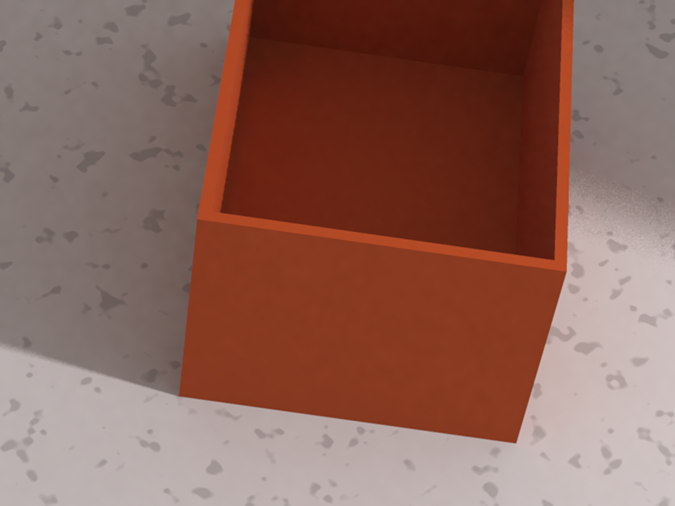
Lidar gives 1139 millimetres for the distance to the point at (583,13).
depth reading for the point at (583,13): 1139 millimetres
